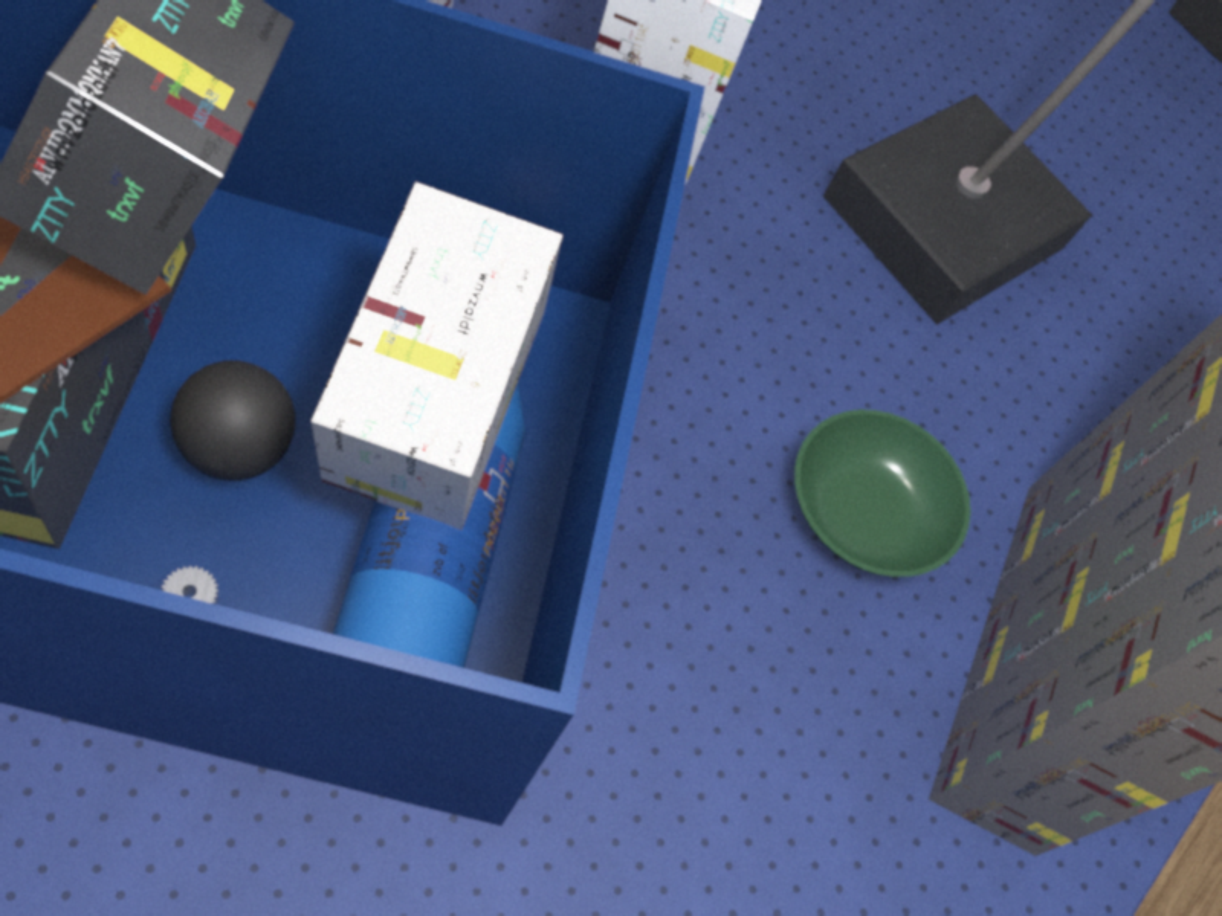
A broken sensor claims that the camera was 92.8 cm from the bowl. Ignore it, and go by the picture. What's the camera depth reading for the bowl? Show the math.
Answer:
Physical size ≈ 9.7 cm
Edges: (815, 427), (948, 560)
Apparent size = √((948 - 815)² + (560 - 427)²) = 188 px
Focal length ≈ 1300 px
Distance from the camera = focal length · physical size / apparent size = 1300 · 9.7 / 188 = 67.1 cm
